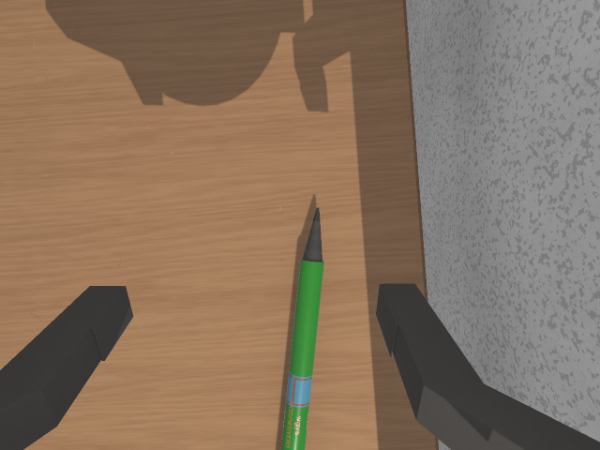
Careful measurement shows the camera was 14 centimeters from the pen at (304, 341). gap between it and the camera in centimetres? 14
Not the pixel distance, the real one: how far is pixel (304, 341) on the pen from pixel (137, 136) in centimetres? 11.8
